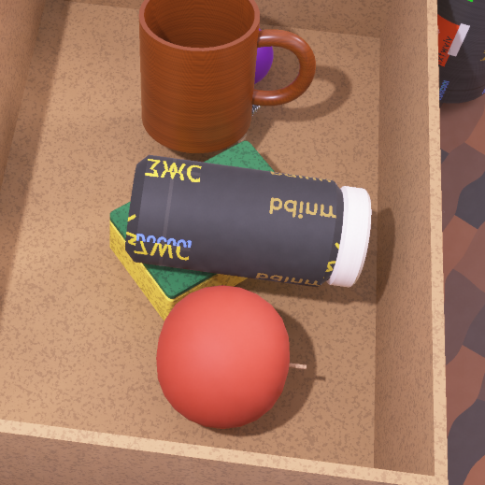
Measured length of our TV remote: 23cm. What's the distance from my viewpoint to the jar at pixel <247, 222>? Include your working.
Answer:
Physical size: about 12.9 cm
Endpoints: (130, 206), (368, 239)
Apparent size = sqrt((368 - 130)^2 + (239 - 206)^2) = 240 px
Focal length: about 970 px
Depth = focal length * physical size / apparent size = 970 * 12.9 / 240 = 52.1 cm
